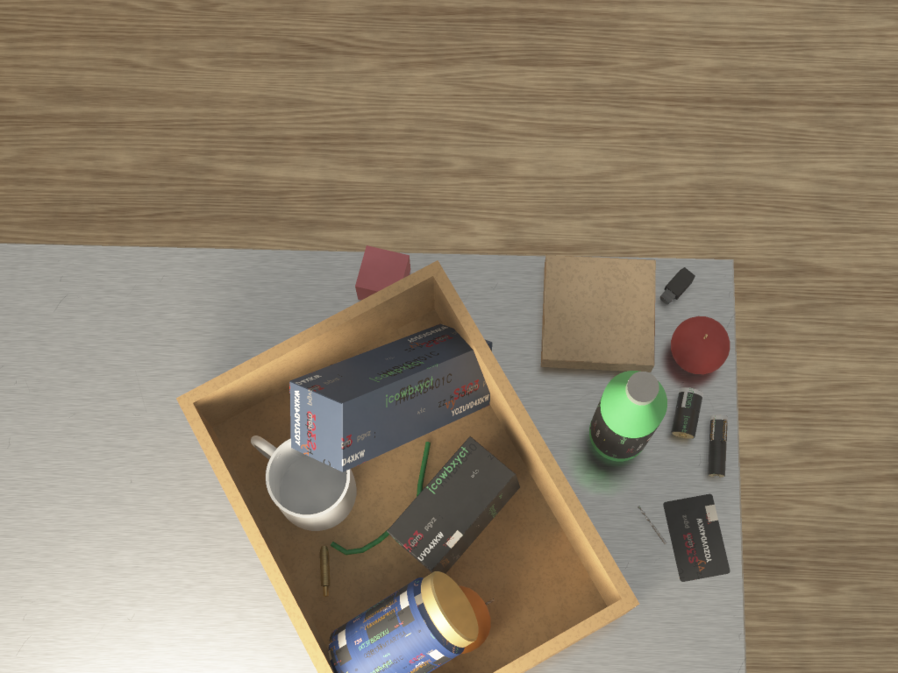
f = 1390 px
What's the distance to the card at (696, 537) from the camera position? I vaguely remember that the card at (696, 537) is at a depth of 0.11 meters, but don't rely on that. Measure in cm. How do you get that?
True size ≈ 8.5 cm
Opposite edges: (687, 498), (705, 578)
Size in pixels = √((705 − 687)² + (578 − 498)²) = 82 px
Depth = focal length × true size / size in pixels = 1390 × 8.5 / 82 = 144.1 cm
